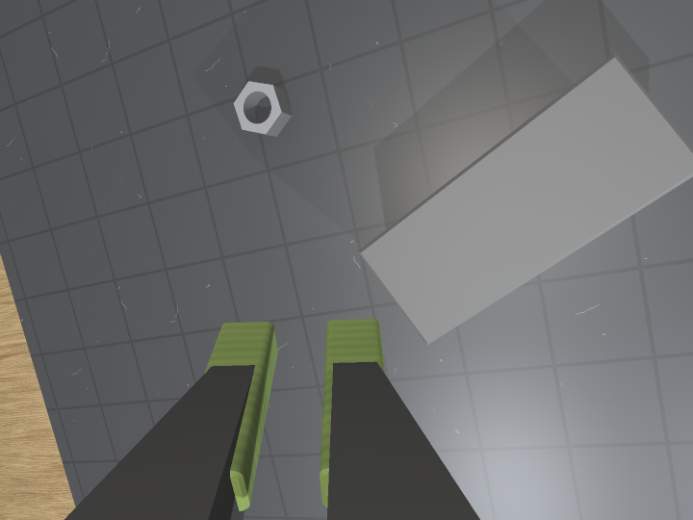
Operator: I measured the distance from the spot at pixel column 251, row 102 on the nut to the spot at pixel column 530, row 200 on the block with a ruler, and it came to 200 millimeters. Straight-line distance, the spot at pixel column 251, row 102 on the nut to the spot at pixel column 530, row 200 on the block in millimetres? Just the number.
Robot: 200
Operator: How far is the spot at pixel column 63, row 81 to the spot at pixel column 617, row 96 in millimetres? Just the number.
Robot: 394
